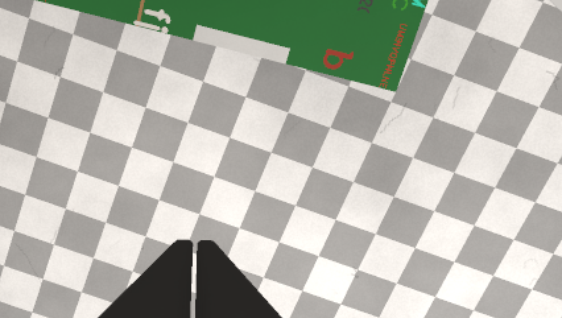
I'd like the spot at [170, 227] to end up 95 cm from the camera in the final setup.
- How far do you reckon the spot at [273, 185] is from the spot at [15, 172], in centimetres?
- about 10.6 cm
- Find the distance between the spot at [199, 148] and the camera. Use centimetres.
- about 25.8 cm
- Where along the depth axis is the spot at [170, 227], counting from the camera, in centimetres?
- about 26.8 cm
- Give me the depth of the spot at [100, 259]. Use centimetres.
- about 27 cm
